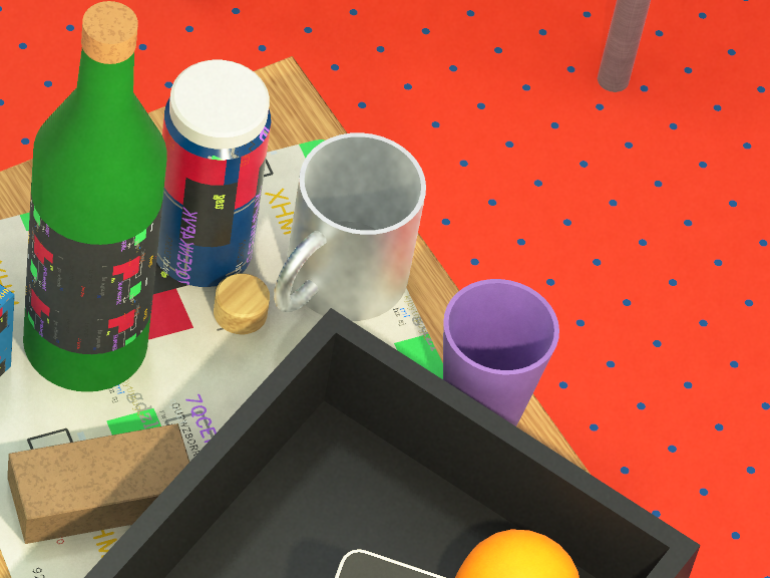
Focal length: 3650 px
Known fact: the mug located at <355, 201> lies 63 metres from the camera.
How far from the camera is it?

That 63 metres doesn't fit this picture. I'd estimate 2.26 metres.

